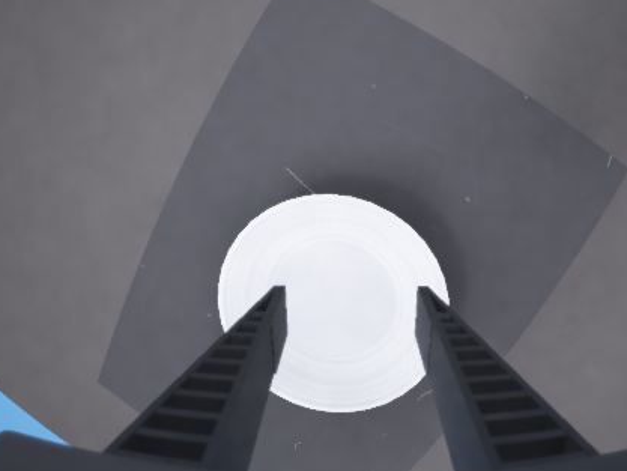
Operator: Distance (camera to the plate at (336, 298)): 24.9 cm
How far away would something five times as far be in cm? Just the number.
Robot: 124.5
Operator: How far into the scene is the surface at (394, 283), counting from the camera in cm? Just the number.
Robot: 24
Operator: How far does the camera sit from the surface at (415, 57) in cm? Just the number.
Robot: 21.7
